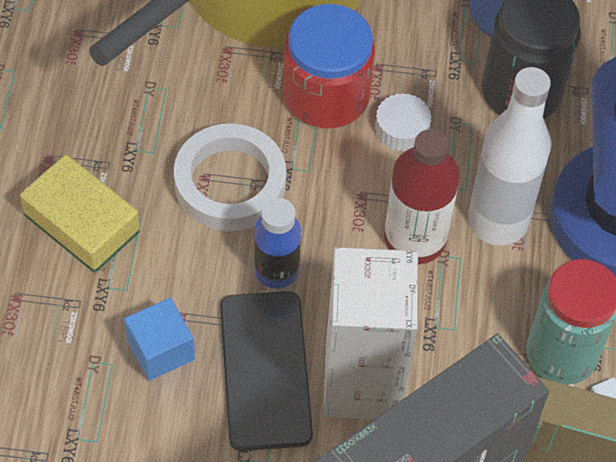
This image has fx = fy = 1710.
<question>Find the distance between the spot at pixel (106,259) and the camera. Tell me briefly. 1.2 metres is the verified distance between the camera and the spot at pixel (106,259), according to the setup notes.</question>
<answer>You said it's 1.2 metres.</answer>
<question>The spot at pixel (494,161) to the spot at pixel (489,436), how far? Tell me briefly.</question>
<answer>Straight line: 0.28 metres.</answer>
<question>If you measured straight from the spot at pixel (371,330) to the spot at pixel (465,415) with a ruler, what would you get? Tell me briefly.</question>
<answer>I get 0.14 metres.</answer>
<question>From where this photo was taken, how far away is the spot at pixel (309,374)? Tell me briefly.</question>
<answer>1.16 metres from the camera.</answer>
